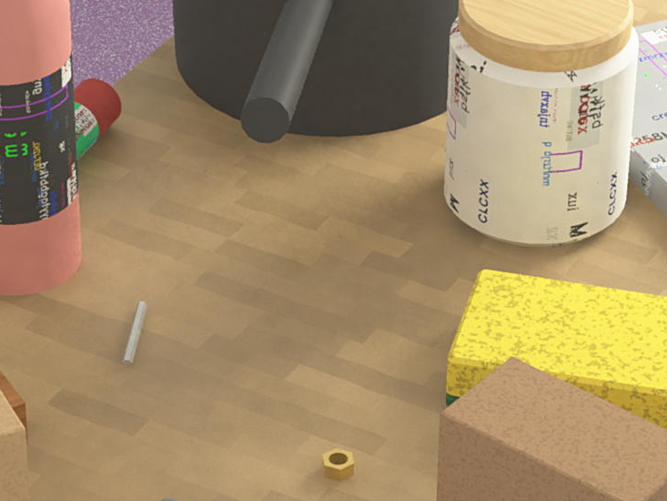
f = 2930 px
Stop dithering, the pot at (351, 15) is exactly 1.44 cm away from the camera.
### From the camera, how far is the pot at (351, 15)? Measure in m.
I think there's been a mix-up: it looks like 1.44 metres, not 1.44 cm.

